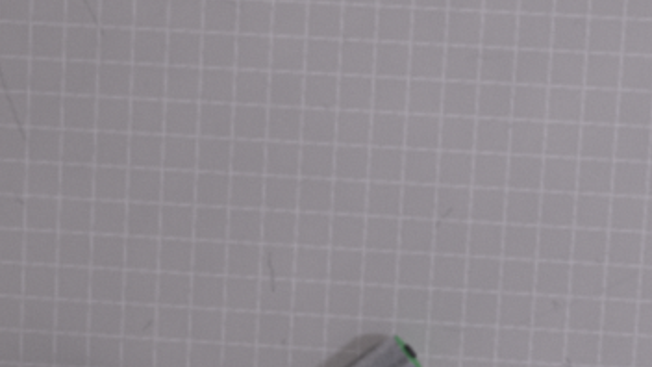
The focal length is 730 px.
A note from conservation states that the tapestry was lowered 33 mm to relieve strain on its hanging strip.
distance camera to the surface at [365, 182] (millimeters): 223
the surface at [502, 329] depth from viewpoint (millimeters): 218
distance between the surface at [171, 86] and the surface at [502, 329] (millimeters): 125
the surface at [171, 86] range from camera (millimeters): 229
